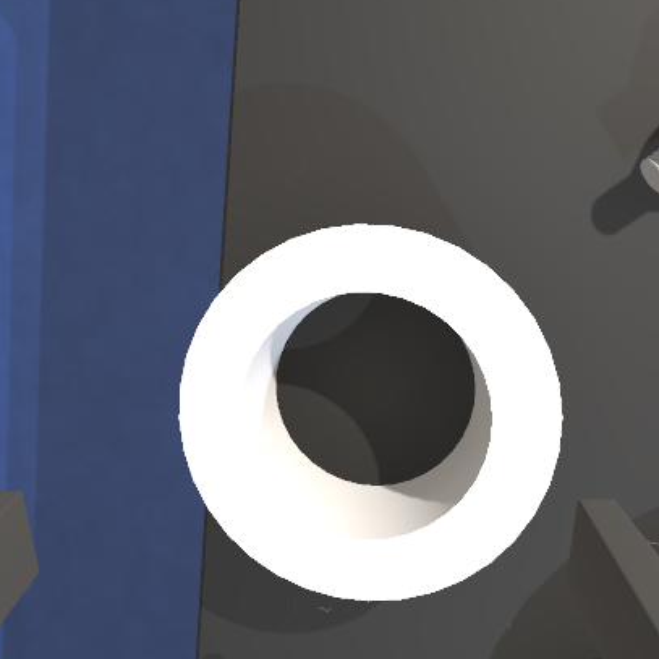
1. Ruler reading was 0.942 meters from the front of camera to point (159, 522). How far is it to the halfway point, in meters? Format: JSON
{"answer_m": 0.471}
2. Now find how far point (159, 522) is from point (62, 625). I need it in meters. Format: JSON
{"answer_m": 0.257}
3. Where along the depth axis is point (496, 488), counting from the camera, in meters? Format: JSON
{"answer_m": 0.15}
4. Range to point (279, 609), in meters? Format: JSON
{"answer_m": 0.206}
